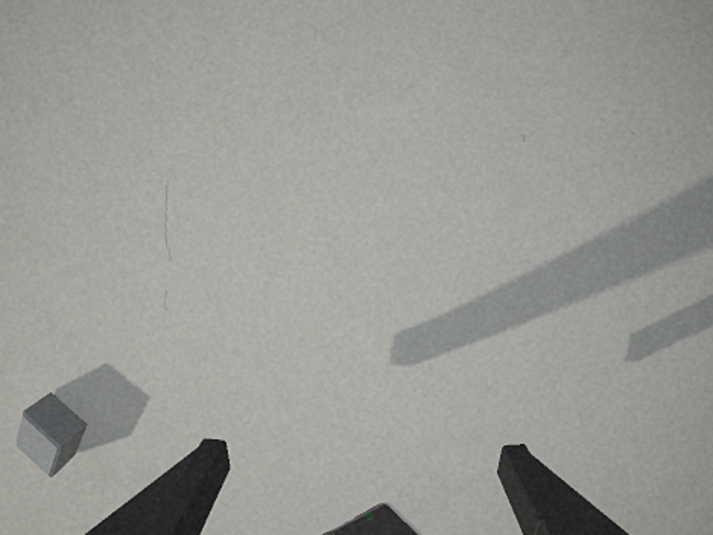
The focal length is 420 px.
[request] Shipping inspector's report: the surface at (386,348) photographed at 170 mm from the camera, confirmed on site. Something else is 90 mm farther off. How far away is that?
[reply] 260 mm
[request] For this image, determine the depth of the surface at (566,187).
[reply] 159 mm
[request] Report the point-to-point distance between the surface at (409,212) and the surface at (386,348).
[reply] 56 mm
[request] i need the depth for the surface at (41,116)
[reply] 159 mm
